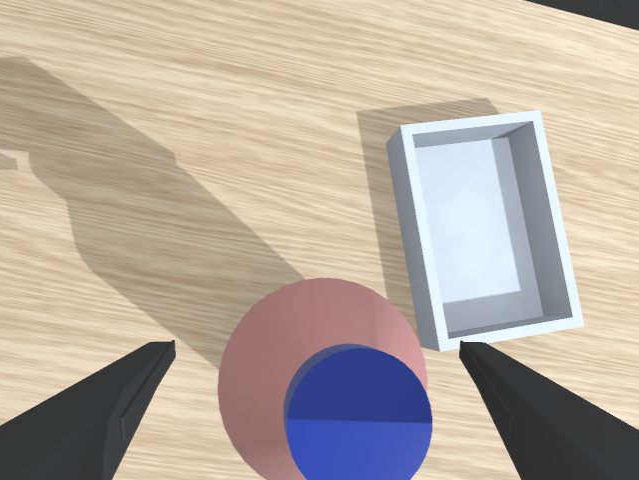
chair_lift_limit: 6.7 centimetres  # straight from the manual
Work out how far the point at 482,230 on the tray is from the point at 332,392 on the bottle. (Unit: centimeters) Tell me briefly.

Close to 21.7 centimetres.

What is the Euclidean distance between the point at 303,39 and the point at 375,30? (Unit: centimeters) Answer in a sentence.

They're about 4.5 centimetres apart.

